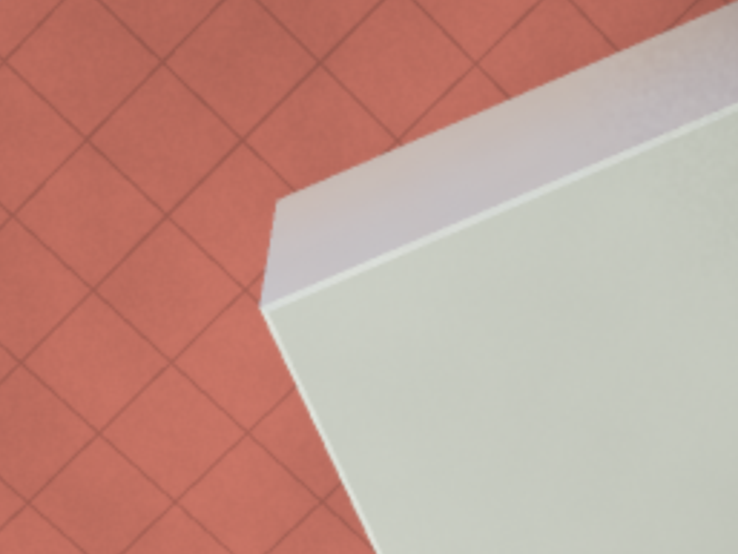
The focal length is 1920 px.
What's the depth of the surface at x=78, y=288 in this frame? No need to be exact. 30 cm
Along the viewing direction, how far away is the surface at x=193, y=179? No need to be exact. 30 cm
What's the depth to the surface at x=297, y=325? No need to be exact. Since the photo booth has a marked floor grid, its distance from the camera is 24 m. Roughly 24 cm. The 24 m figure must have the wrong number or unit.
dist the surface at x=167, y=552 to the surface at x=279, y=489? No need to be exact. 2 cm
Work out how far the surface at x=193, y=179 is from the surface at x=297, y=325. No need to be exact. 7 cm
